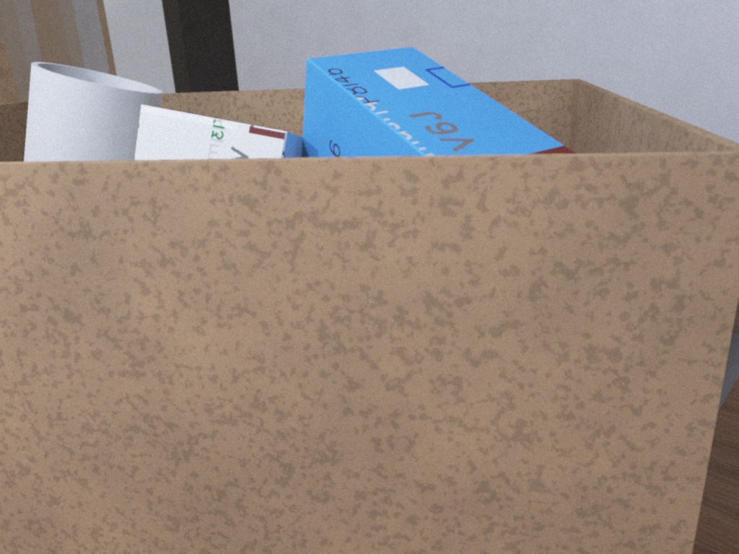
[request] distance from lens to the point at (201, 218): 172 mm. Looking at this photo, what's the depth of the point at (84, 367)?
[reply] 198 mm
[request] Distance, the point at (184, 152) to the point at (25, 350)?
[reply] 141 mm
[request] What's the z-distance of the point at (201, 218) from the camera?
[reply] 172 mm
